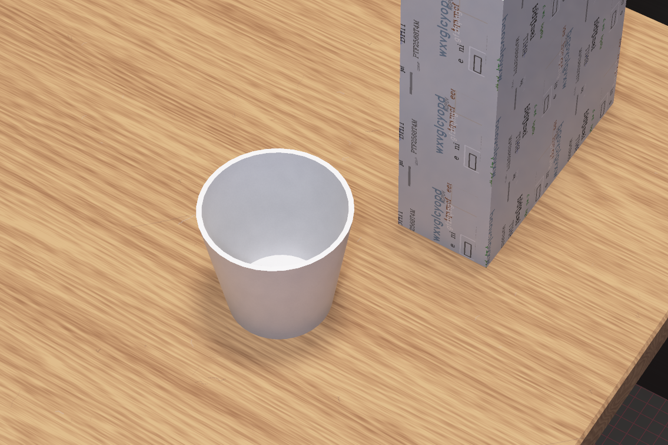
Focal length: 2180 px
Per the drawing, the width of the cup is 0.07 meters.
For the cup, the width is 0.07 meters.
